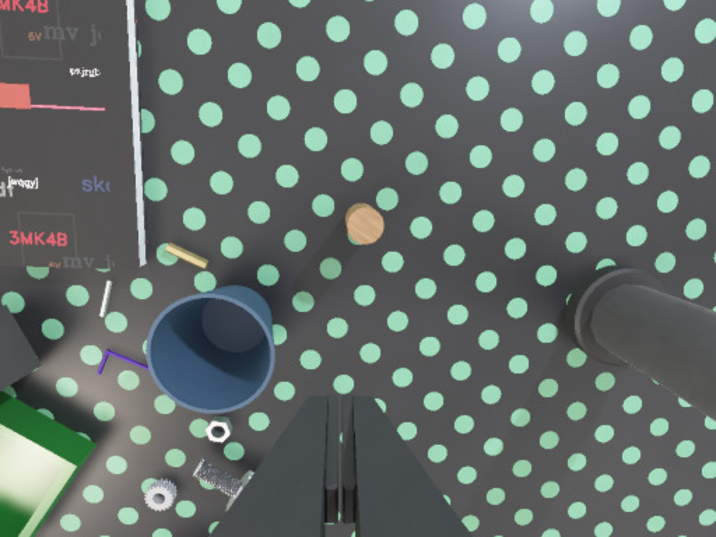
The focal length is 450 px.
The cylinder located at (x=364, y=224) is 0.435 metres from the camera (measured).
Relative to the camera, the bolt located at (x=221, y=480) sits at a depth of 0.533 metres.
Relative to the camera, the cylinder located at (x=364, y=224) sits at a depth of 0.435 metres.
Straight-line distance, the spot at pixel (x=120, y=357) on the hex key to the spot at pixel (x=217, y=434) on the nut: 0.146 metres.
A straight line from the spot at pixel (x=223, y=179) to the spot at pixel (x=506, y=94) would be 0.326 metres long.
